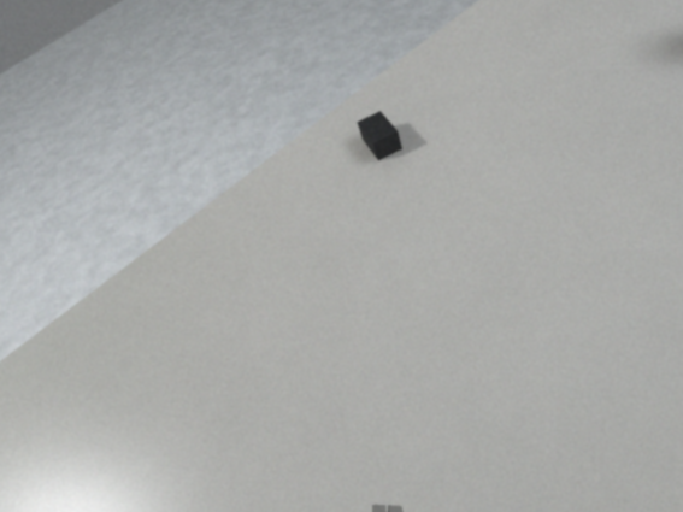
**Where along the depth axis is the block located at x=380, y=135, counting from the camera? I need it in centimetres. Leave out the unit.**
36.9

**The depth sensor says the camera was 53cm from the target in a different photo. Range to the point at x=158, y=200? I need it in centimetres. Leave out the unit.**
175.5

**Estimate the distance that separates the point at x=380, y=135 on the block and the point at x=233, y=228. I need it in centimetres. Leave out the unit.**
14.1

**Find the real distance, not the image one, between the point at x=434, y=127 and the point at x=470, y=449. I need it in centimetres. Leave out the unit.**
26.1

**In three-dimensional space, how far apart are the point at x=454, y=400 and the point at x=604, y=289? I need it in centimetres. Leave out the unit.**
10.2

